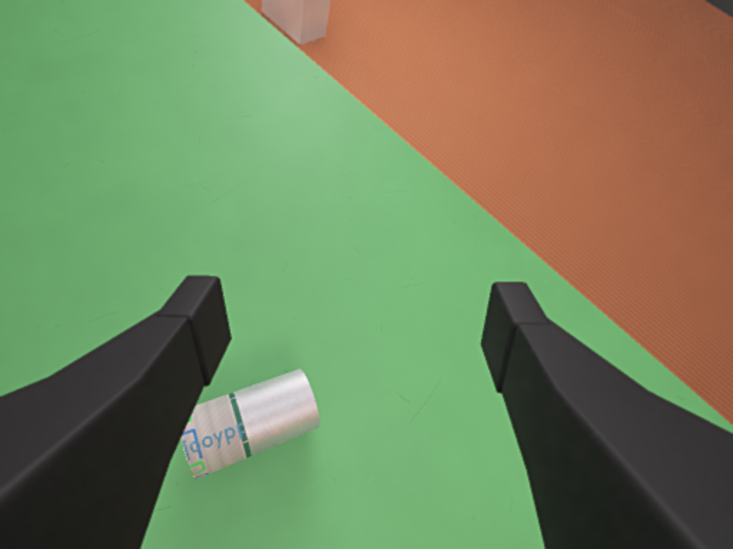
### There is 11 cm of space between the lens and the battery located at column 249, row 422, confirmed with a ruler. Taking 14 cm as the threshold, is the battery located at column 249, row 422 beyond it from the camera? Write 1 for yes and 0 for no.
0

